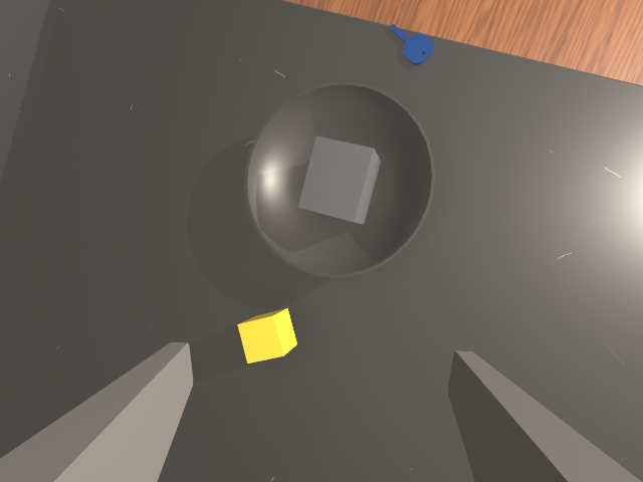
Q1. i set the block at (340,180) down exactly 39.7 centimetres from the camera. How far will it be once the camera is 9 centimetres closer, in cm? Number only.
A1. 30.7

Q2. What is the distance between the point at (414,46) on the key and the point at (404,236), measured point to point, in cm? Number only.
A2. 23.5

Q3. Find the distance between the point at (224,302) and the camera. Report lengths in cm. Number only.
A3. 52.3

